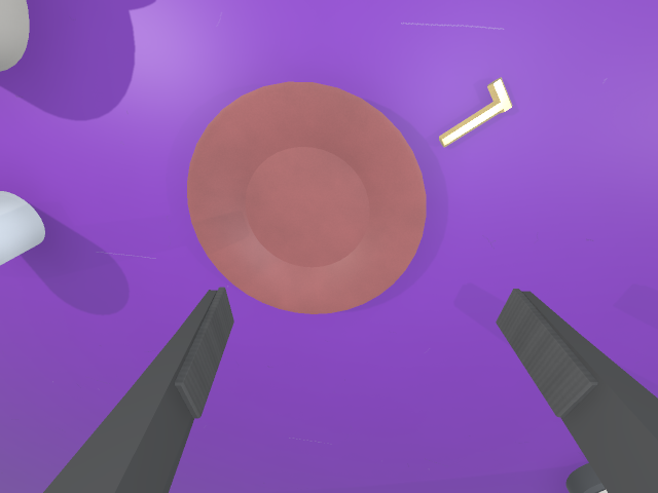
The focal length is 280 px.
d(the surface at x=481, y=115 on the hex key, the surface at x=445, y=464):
35.6 cm.
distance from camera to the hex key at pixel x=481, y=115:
15.3 cm.
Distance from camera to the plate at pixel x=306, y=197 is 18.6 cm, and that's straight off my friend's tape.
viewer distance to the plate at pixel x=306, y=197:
18.6 cm.
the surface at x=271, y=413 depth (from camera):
30 cm.
